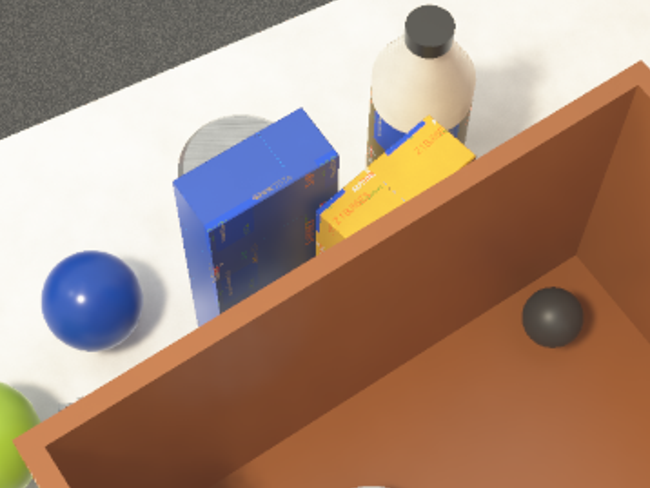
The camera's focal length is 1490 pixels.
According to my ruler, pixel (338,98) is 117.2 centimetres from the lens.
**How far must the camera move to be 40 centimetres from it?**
77.2 centimetres.

